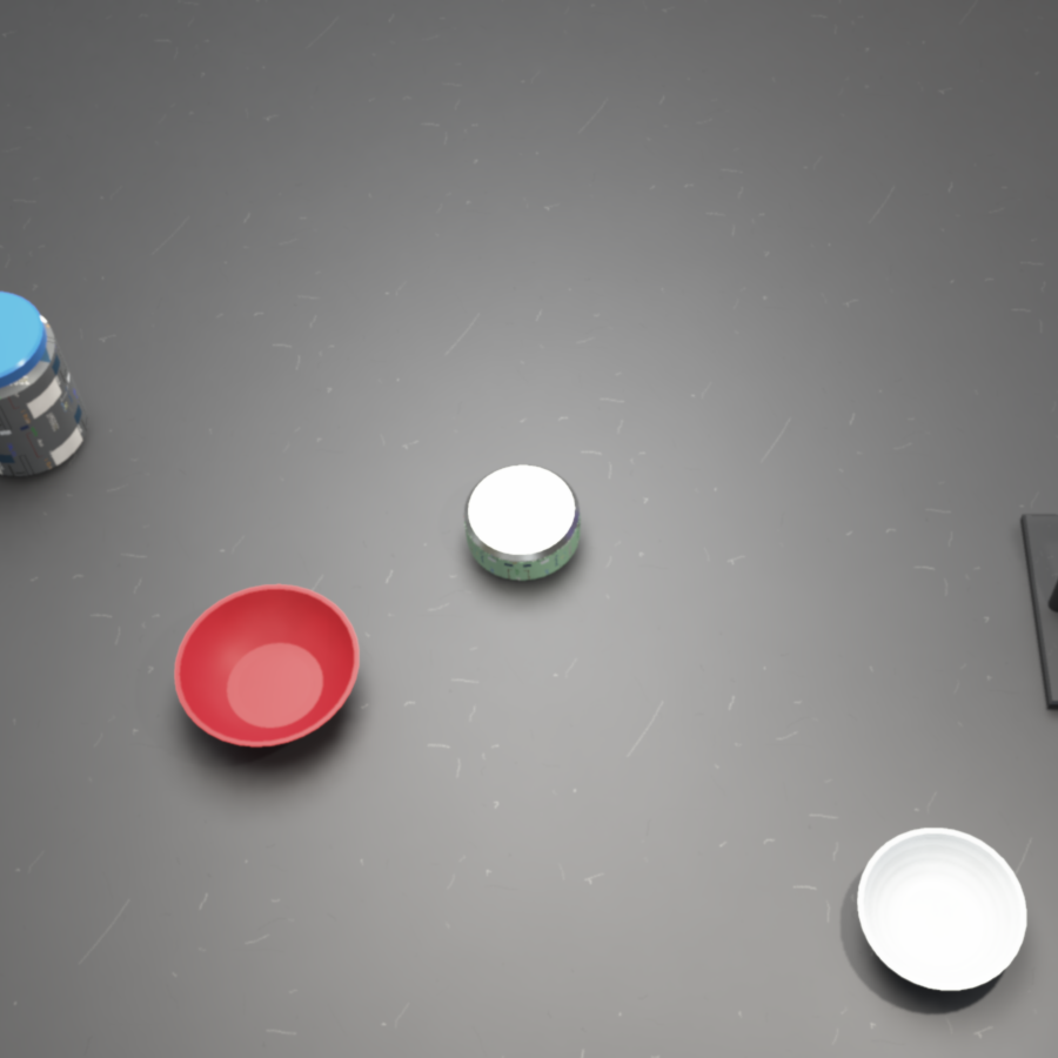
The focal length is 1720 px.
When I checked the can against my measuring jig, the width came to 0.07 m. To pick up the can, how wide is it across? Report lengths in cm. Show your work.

Real size ≈ 7.0 cm (as stated)
Answer: 7.0 cm
